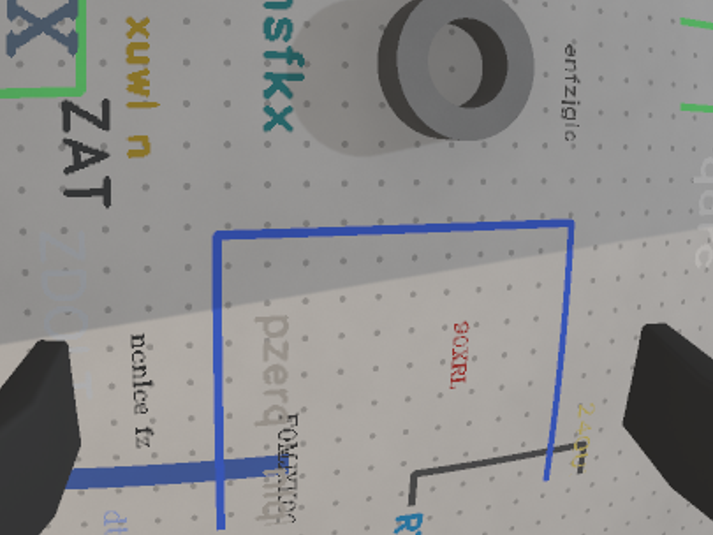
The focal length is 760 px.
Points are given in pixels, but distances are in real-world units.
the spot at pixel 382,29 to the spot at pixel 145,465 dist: 182 mm.
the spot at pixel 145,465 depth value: 267 mm.
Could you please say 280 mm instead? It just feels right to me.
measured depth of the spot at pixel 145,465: 267 mm.
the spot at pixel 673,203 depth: 325 mm.
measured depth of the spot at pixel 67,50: 230 mm.
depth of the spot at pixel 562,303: 313 mm.
